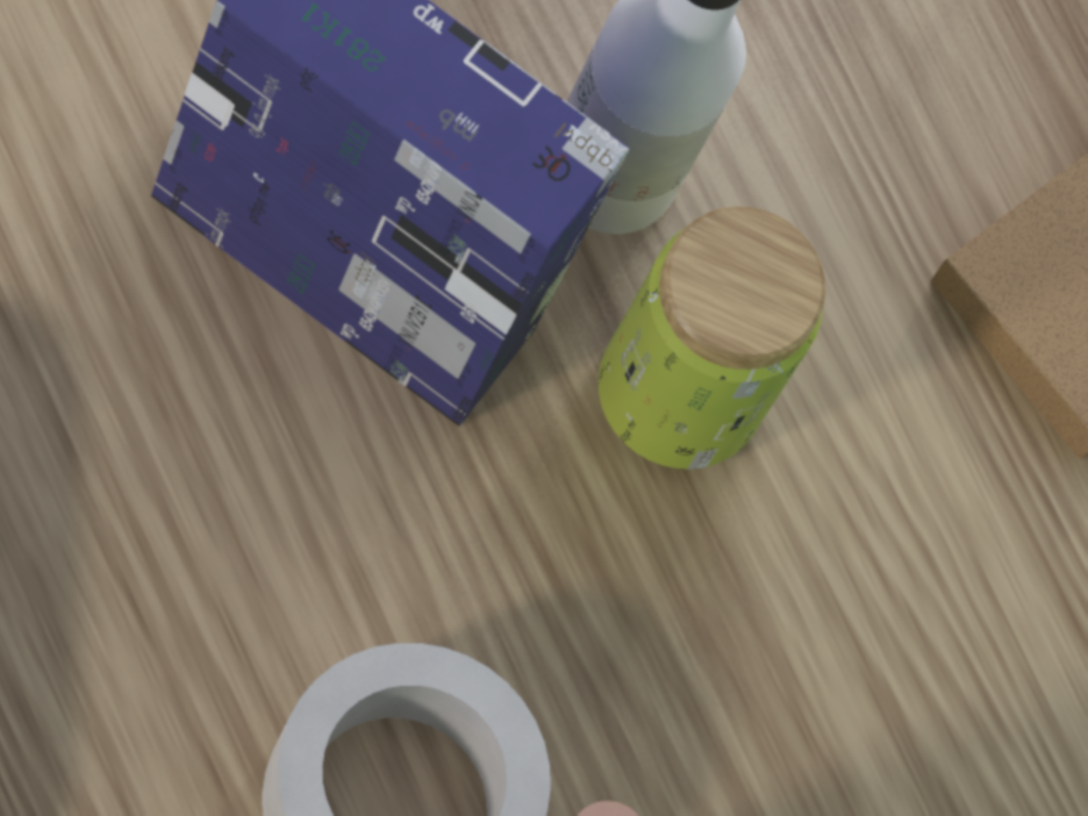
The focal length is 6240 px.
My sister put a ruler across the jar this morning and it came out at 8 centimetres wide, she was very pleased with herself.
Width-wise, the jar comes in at 8 centimetres.
